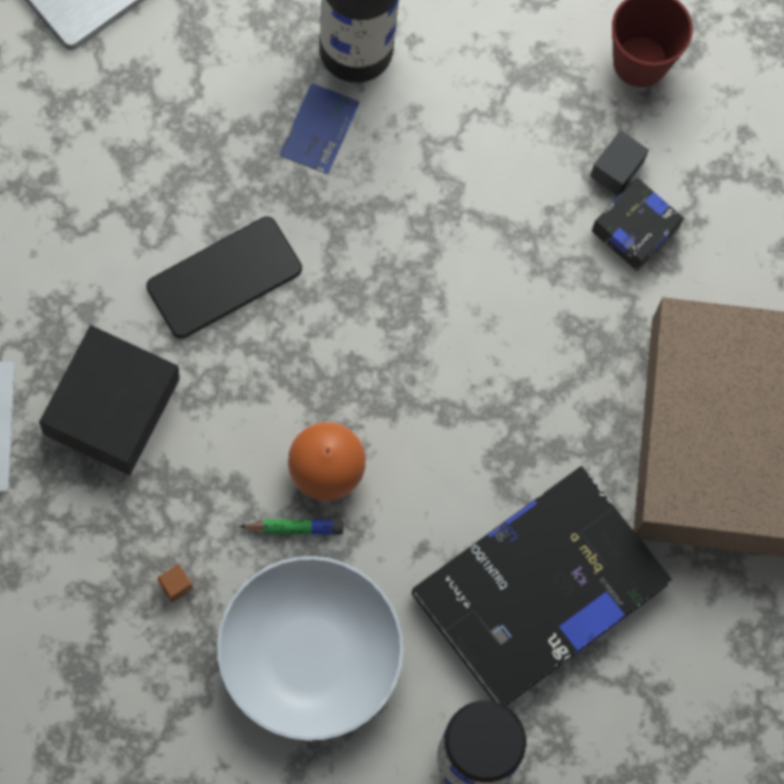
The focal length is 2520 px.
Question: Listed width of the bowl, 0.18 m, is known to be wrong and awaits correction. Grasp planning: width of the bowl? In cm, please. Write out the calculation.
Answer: Depth ≈ 235.8 cm
Edges: (217, 647), (402, 647)
Apparent span = 402 - 217 = 185 px
True span = depth × apparent span / focal length = 235.8 × 185 / 2520 = 17.3 cm
